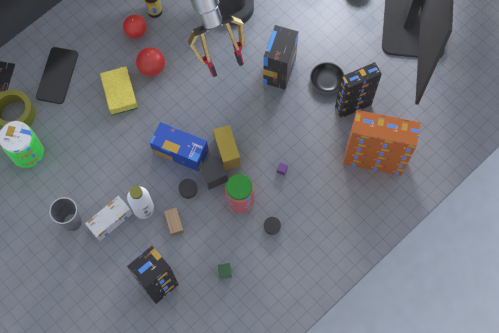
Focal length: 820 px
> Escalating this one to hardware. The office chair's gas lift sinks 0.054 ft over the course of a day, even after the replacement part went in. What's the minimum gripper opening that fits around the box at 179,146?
For the box at 179,146, the width is 0.3 ft.
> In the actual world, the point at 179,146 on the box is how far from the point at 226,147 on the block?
The distance from the point at 179,146 on the box to the point at 226,147 on the block is 0.4 ft.
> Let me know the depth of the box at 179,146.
Relative to the camera, the box at 179,146 sits at a depth of 6.8 ft.
